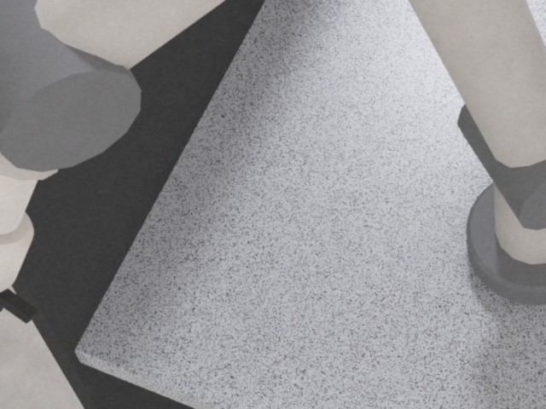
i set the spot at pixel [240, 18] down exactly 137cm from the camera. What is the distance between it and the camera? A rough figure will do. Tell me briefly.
From what you told me, 137cm.

